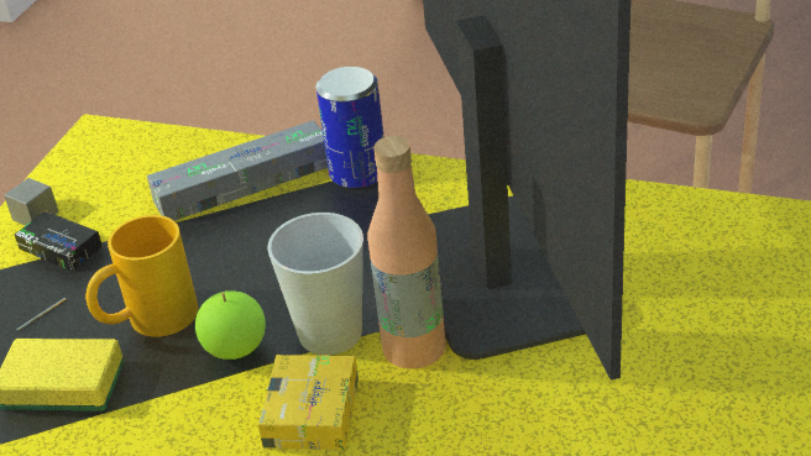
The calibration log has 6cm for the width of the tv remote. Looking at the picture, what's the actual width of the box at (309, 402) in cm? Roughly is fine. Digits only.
8
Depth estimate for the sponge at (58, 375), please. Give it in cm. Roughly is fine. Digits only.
116
